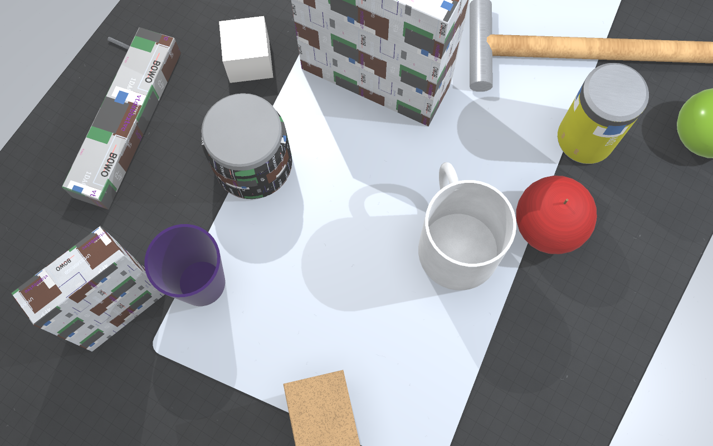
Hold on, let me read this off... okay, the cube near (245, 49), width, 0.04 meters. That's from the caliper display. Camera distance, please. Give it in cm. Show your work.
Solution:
Physical size = 4.0 cm (from the question)
Opposite edges: (222, 52), (269, 46)
Apparent size = √((269 − 222)² + (52 − 46)²) = 47 px
Focal length ≈ 790 px
Depth = focal length × physical size / apparent size = 790 × 4.0 / 47 = 67.2 cm
